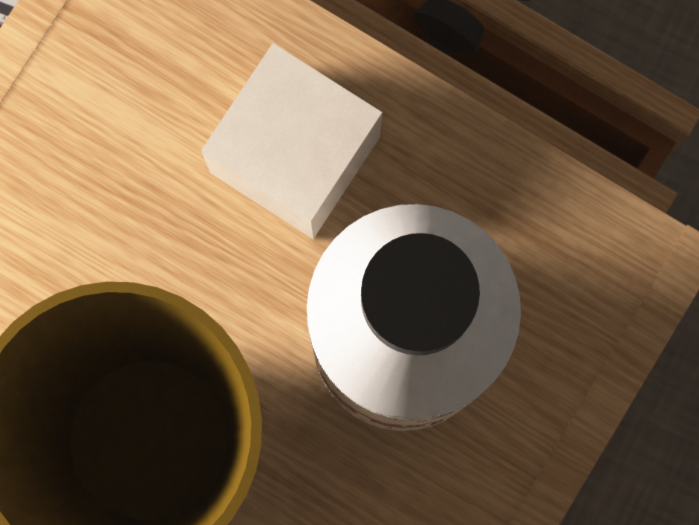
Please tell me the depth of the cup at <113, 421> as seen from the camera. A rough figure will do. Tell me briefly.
Depth: 0.61 meters.

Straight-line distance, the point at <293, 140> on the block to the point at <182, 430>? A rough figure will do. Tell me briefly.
Just about 0.1 meters.

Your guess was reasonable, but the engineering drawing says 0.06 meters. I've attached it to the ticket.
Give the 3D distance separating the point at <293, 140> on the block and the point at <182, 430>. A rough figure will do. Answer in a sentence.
You said it's 0.06 meters.

